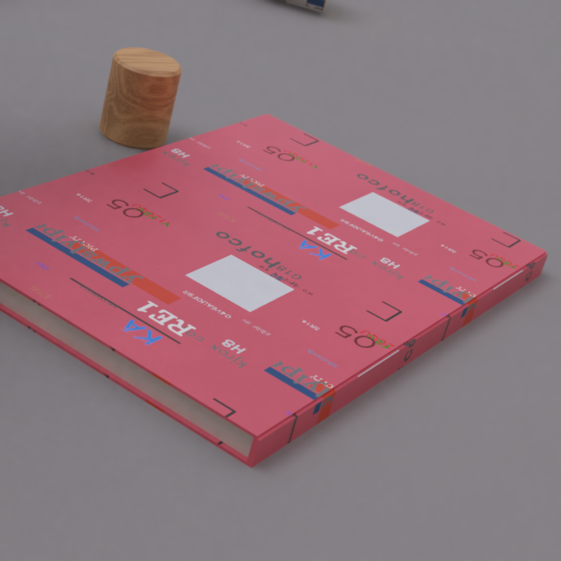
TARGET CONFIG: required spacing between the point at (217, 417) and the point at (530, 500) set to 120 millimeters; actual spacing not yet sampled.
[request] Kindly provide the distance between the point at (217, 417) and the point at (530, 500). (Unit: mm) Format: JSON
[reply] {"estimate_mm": 97}
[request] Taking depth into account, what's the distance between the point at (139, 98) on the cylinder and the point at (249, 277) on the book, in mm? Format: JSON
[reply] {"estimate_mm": 119}
